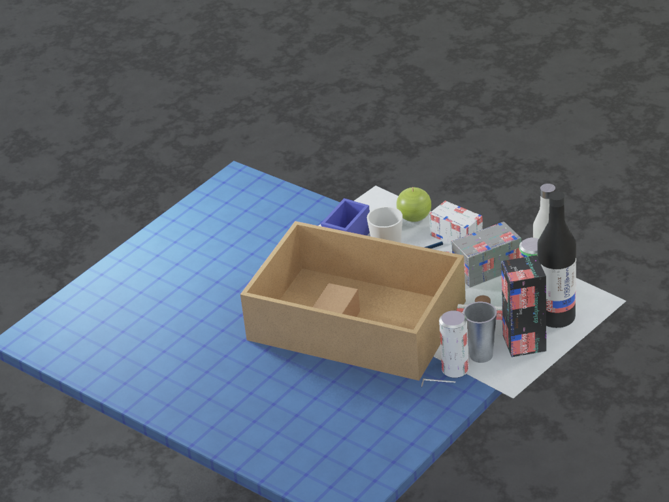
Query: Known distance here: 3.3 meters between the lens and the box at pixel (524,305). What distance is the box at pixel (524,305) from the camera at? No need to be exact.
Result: 3.3 meters
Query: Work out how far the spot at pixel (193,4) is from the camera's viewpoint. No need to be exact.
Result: 6 meters
